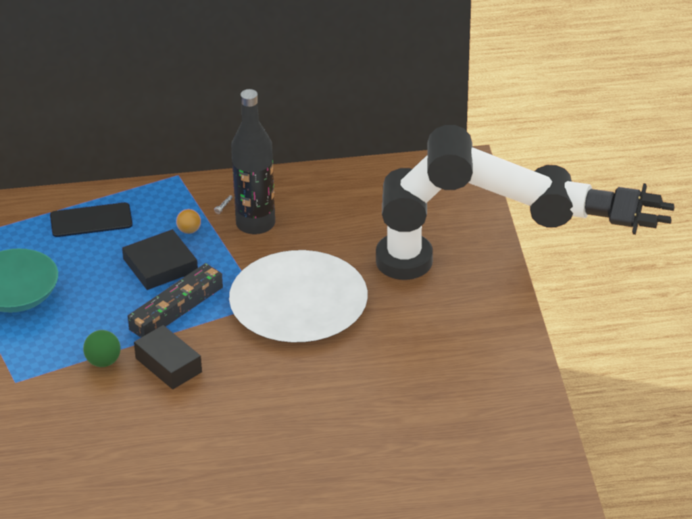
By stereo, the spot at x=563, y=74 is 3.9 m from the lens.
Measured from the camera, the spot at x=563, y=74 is 3.9 m away.
